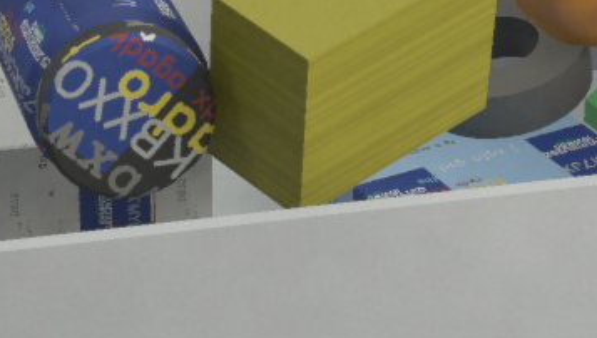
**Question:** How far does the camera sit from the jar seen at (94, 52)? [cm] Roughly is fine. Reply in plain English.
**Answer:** That's 94 cm.

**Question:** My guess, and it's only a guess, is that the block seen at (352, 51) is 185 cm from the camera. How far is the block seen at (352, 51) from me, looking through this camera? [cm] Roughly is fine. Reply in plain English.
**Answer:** It's roughly 93 cm from the lens.

